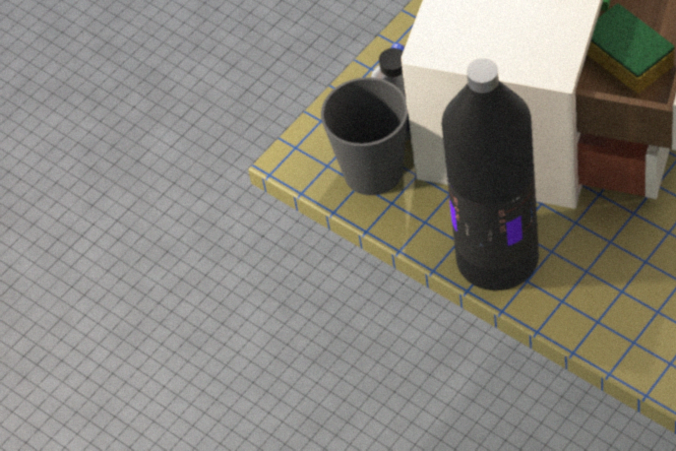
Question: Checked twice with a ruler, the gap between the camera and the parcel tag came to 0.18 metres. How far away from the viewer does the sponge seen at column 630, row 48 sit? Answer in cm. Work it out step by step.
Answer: True span ≈ 8.9 cm
Edge pixels: (597, 23), (662, 74)
Apparent span = √((662 - 597)² + (74 - 23)²) = 83 px
Focal length ≈ 2180 px
Depth = focal length × true span / apparent span = 2180 × 8.9 / 83 = 233.8 cm
